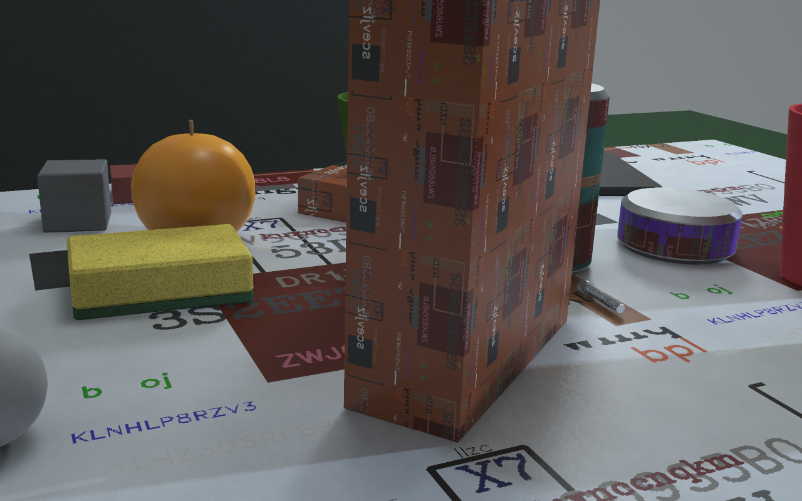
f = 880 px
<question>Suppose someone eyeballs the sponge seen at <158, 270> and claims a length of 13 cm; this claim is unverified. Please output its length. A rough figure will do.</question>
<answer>10 cm</answer>
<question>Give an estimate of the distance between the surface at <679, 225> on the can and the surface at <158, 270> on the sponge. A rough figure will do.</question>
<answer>35 cm</answer>
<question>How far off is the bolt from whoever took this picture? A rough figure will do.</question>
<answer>53 cm</answer>
